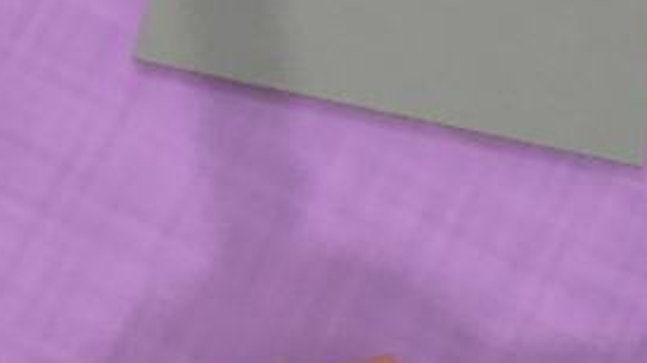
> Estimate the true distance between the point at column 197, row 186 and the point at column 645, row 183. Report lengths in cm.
9.3 cm.
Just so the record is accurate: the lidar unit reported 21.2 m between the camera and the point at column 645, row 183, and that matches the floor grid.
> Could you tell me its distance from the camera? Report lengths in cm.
It looks closer to 21.2 cm, so I'd double-check that 21.2 m.
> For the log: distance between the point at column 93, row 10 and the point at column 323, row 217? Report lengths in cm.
6.2 cm.
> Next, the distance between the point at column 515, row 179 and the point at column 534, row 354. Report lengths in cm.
3.6 cm.
